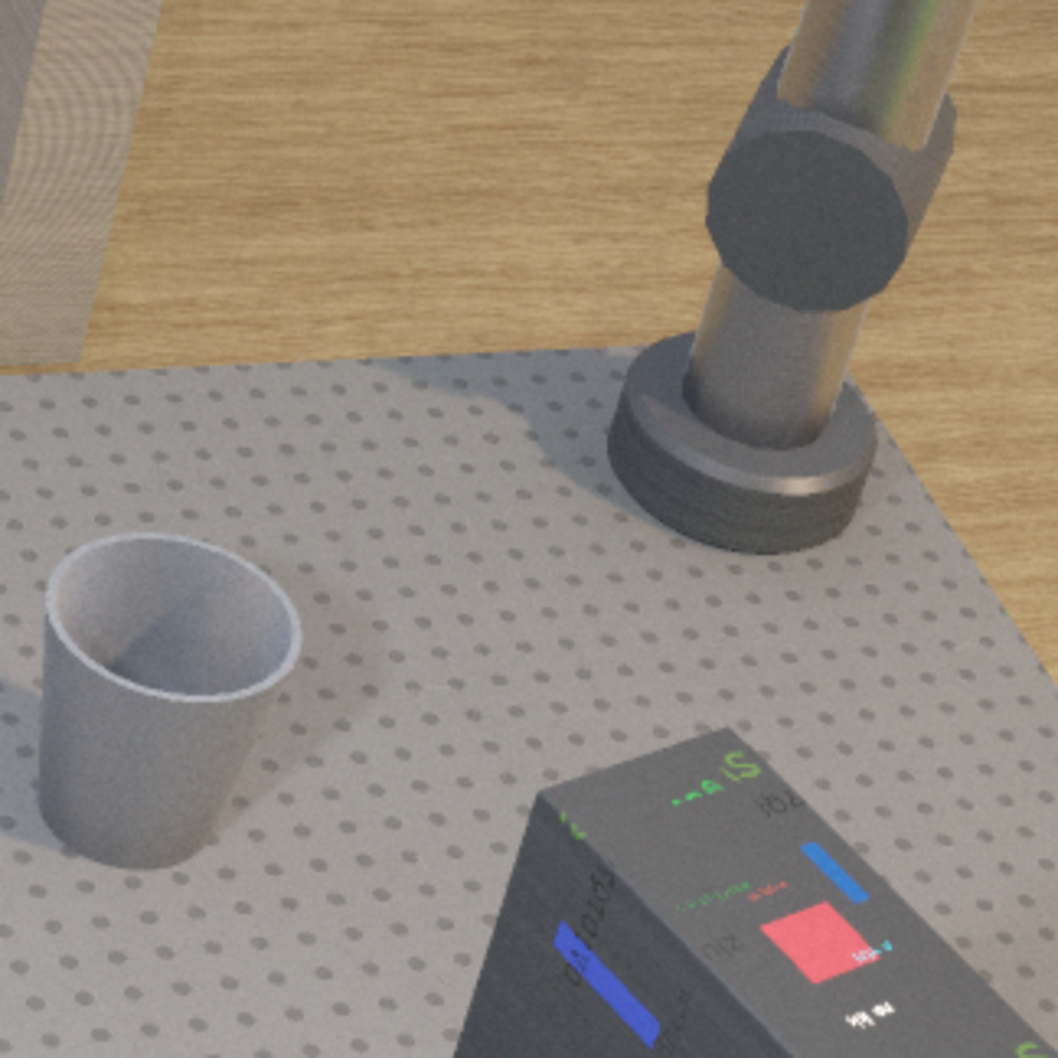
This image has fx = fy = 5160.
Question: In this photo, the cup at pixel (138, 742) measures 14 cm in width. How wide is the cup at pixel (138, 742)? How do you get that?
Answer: Physical size = 14.0 cm (your figure)
So the width is 14.0 cm.
